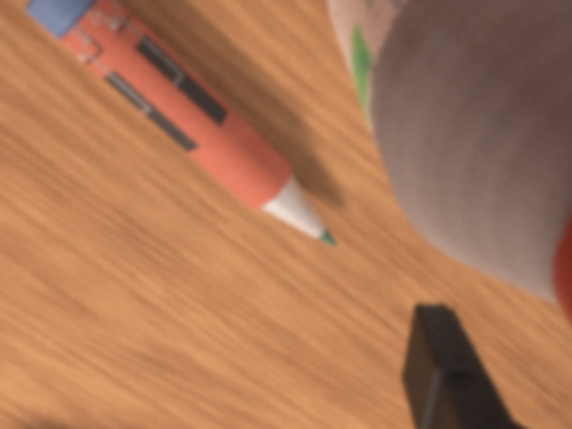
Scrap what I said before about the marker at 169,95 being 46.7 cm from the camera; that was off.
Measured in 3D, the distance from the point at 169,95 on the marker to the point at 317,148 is 5.1 cm.
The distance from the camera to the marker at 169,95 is 14.4 cm.
